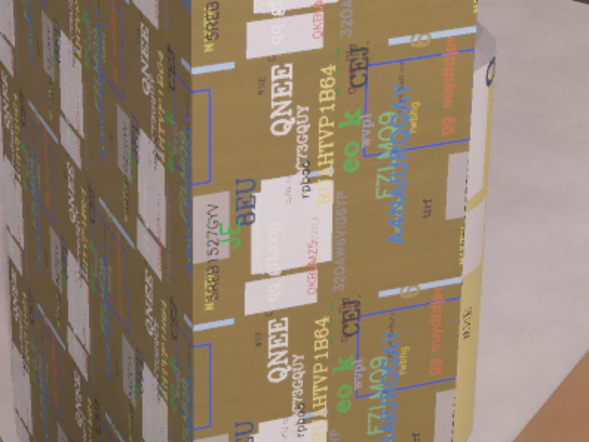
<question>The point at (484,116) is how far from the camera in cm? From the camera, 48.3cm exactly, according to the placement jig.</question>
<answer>48.3cm.</answer>
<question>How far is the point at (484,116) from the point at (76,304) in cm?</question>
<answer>9.5cm.</answer>
